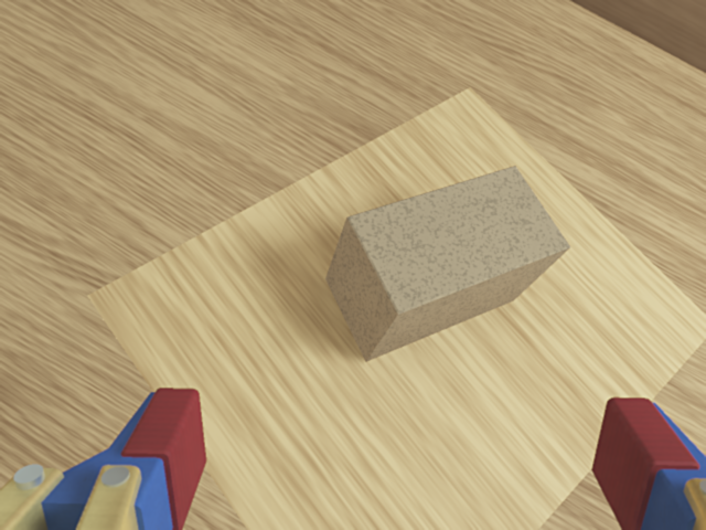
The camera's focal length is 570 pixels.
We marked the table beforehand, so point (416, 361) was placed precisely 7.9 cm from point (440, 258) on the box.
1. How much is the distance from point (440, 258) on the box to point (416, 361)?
7.9 cm
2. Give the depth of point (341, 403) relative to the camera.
32.1 cm
